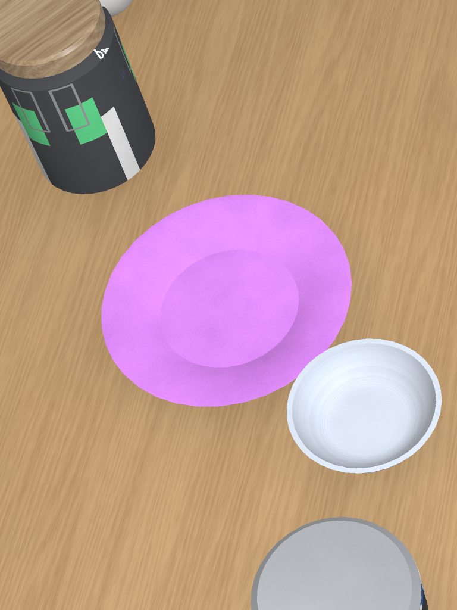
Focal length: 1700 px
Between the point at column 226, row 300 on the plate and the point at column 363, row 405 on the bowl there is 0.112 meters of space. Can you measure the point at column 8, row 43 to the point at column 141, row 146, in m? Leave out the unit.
0.115
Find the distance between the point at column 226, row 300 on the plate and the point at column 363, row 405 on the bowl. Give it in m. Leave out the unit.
0.112
